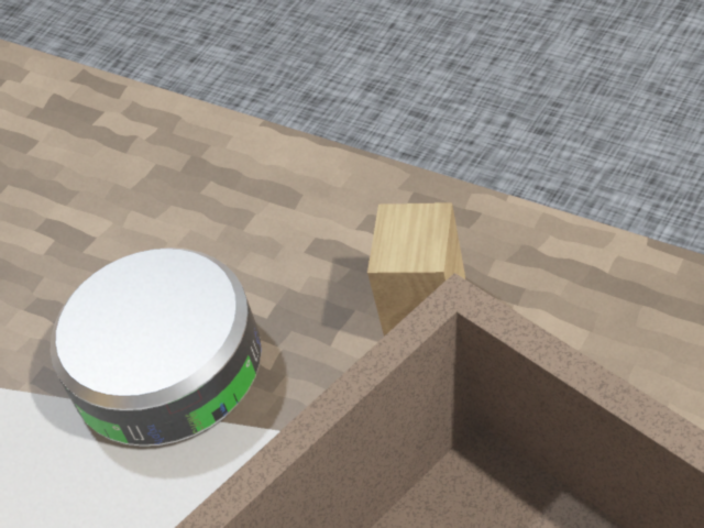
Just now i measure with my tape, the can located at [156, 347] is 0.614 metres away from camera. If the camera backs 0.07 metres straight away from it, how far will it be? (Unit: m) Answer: 0.684
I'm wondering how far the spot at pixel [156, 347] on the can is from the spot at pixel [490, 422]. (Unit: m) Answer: 0.148
